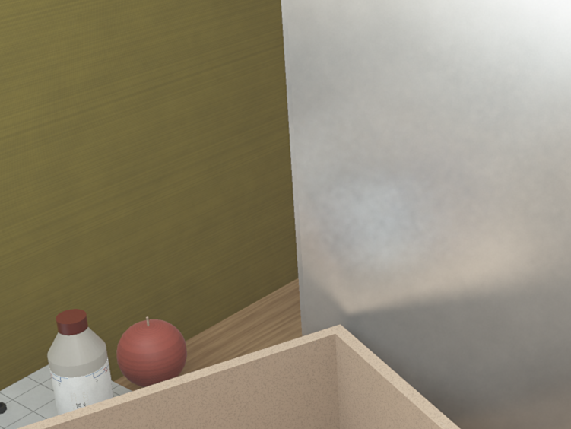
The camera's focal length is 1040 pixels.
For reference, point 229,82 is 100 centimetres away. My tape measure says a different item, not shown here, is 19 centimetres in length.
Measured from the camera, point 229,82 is 100 centimetres away.
